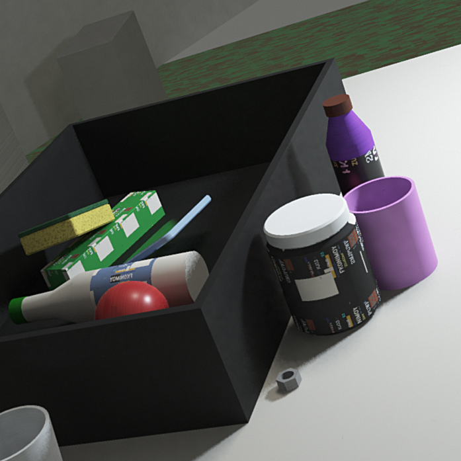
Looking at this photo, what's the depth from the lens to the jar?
The jar sits about 38.9 inches away.

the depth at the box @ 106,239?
I'd estimate 52.8 inches.

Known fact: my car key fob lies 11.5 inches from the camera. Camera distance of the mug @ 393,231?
Estimated at 40.7 inches.

